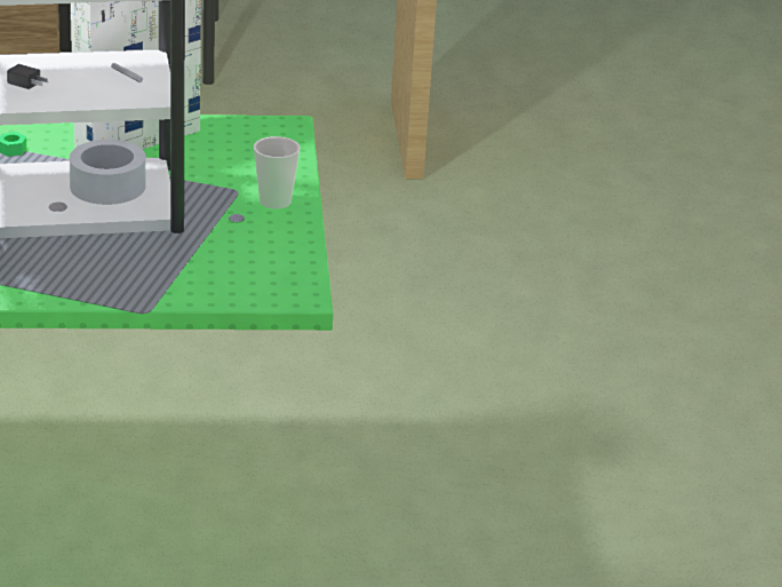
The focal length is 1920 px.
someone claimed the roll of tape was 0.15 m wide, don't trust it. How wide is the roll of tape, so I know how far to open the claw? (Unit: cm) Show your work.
Depth ~ 271.0 cm
Edge pixels: (70, 172), (144, 172)
Size in the image = 144 - 70 = 74 px
True size = depth * size in the image / focal length = 271.0 * 74 / 1920 = 10.4 cm
